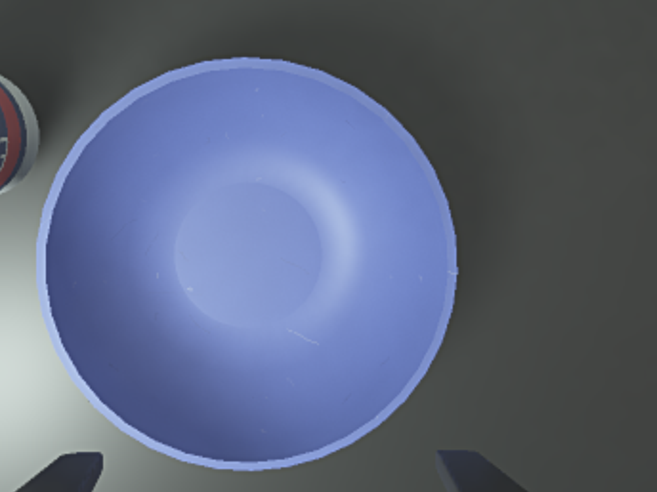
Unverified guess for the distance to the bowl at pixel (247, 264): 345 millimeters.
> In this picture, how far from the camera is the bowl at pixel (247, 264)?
267 millimeters
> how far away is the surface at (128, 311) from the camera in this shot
255 millimeters
